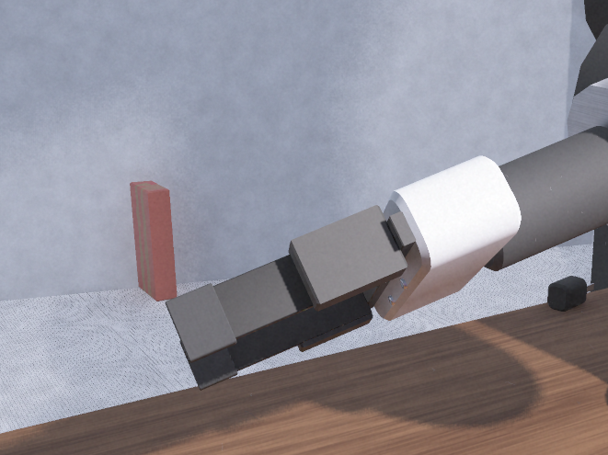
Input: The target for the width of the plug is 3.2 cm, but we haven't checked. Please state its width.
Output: Around 2.7 cm
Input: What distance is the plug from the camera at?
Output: Around 86.1 cm
